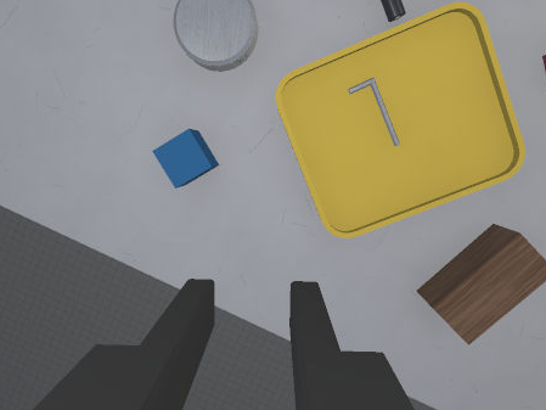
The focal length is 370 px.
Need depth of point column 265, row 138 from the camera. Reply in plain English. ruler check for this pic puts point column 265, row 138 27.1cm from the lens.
You said it's 27.1cm.
